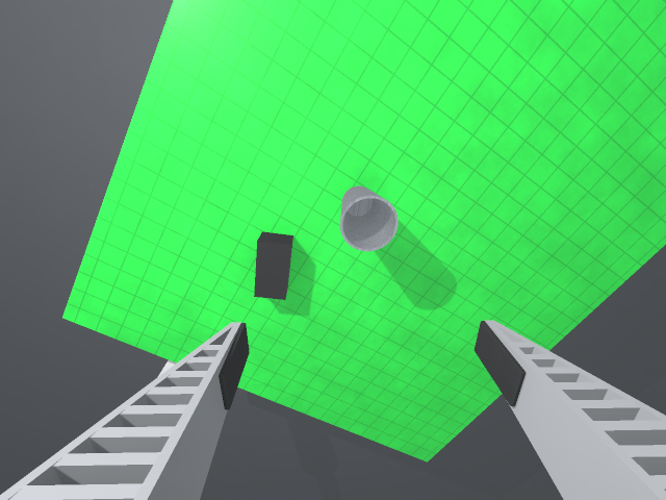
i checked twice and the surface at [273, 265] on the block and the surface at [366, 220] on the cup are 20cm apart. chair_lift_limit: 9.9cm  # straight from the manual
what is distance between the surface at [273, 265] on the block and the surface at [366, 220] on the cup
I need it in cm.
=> 20cm.
